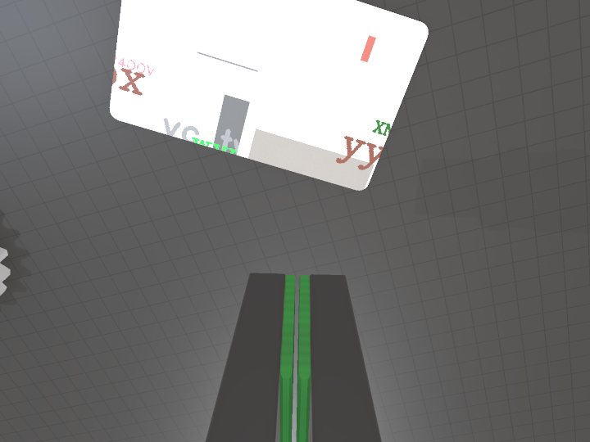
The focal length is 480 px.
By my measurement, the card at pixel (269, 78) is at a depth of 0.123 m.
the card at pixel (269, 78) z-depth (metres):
0.123
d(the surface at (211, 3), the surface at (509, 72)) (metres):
0.076
